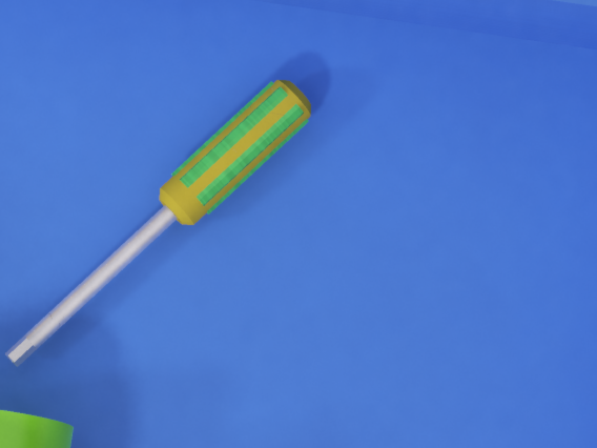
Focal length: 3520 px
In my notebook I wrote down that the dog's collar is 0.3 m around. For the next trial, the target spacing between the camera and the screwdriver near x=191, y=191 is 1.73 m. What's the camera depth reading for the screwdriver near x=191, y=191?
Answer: roughly 1.33 m
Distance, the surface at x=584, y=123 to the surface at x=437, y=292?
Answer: roughly 0.09 m
